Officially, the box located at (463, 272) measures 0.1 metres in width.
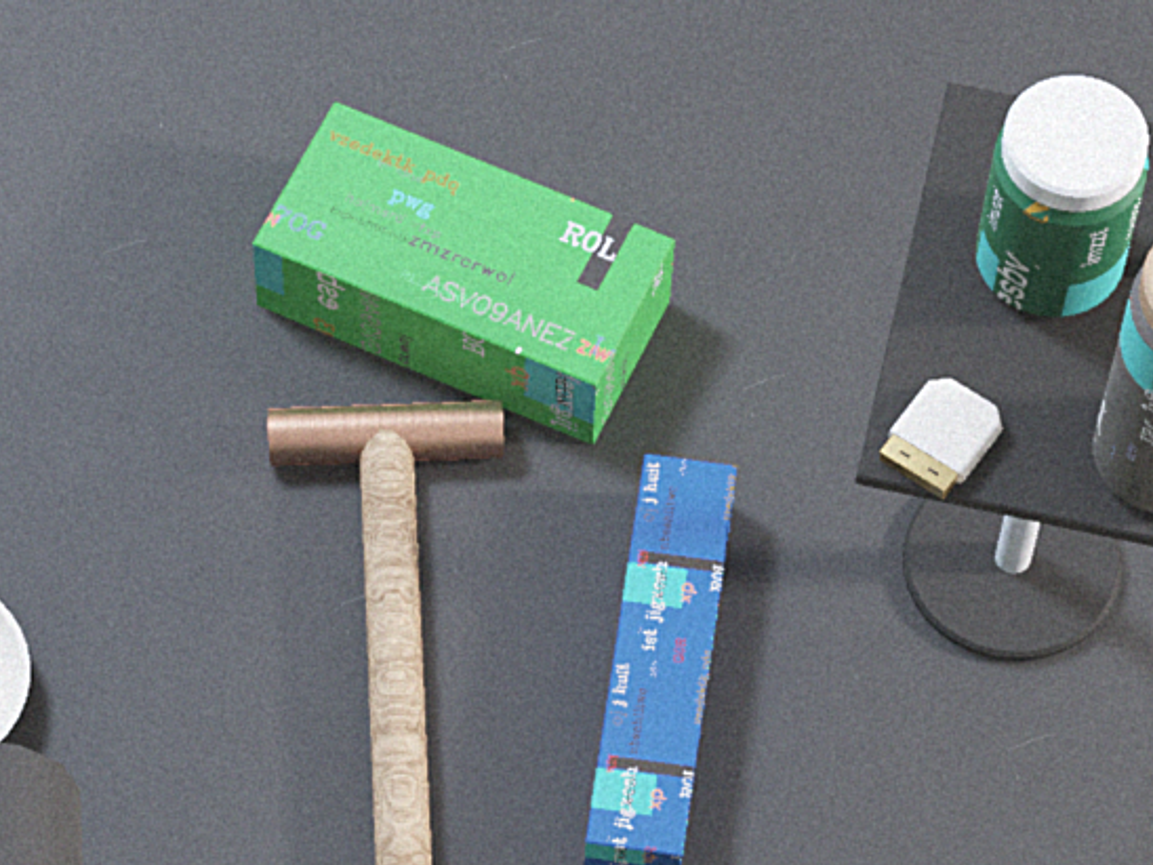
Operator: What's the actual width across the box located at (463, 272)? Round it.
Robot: 0.1 metres.
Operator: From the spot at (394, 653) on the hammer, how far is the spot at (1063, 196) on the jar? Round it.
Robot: Approx. 0.4 metres.
